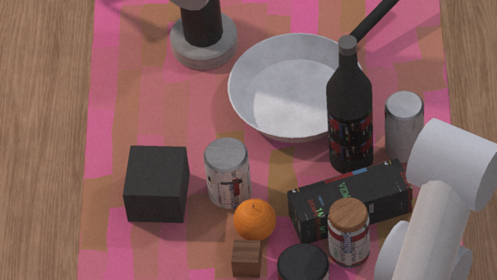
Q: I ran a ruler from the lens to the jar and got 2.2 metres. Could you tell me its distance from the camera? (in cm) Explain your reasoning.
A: Depth ≈ 220.0 cm (from the question)
Answer: 220.0 cm
